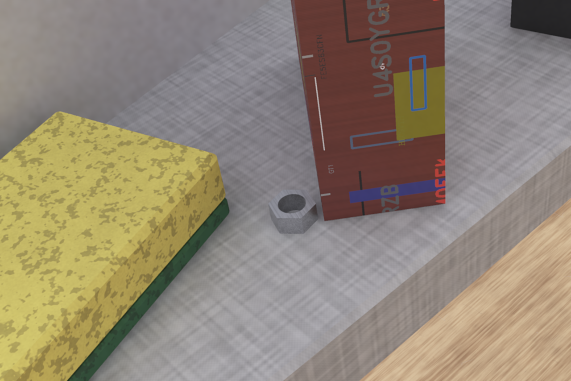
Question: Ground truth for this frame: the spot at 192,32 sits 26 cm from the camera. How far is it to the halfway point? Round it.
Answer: 13 cm.

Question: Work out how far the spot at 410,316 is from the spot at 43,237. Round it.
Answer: 8 cm.

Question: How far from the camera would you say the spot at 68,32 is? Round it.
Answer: 22 cm.

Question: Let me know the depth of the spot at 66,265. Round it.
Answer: 17 cm.

